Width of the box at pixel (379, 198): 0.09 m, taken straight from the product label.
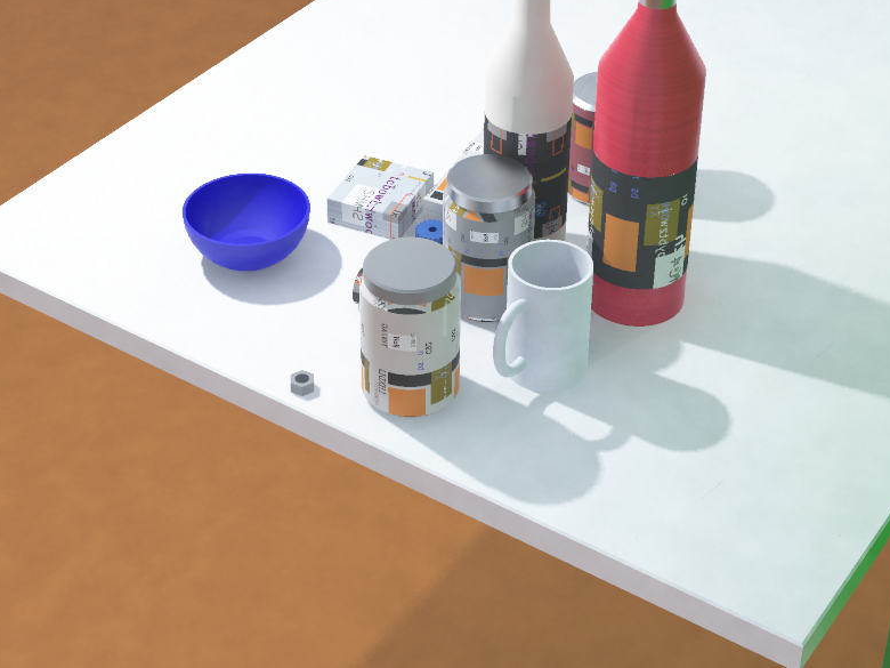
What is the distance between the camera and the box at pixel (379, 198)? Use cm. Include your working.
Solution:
True span: about 9.0 cm, as given
Opposite edges: (337, 186), (422, 208)
Apparent span = sqrt((422 - 337)^2 + (208 - 186)^2) = 88 px
Focal length: about 1900 px
Distance = focal length * true span / apparent span = 1900 * 9.0 / 88 = 194.3 cm
